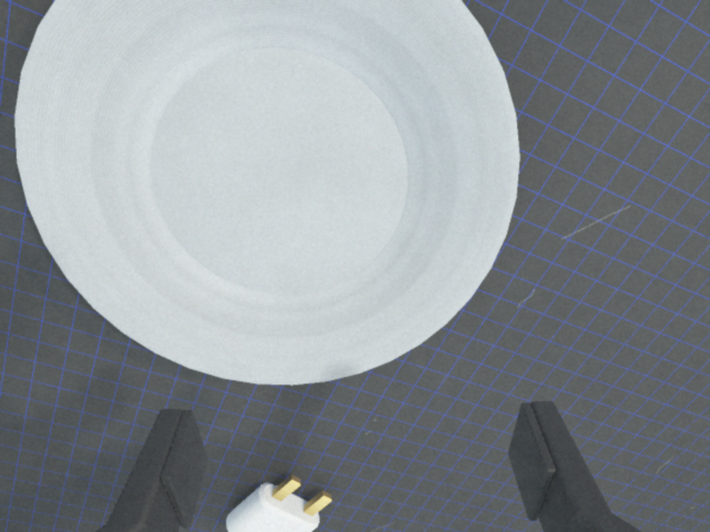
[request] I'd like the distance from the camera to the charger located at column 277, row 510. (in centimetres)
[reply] 25.9 centimeters
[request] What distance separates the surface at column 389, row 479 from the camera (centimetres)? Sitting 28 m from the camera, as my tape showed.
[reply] I think there's been a mix-up: it looks like 27.5 centimeters, not 28 m.
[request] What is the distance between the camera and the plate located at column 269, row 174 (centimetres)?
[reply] 18.1 centimeters
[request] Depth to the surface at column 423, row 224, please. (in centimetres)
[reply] 19 centimeters
